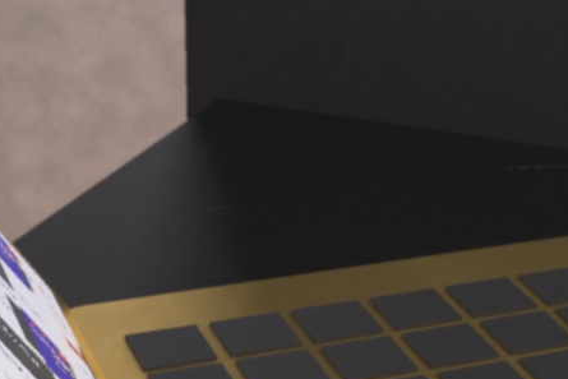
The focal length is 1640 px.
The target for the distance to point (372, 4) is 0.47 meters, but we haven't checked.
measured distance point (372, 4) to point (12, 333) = 0.266 meters
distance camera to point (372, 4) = 0.511 meters
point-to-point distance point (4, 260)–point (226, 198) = 0.144 meters
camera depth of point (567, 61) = 0.493 meters
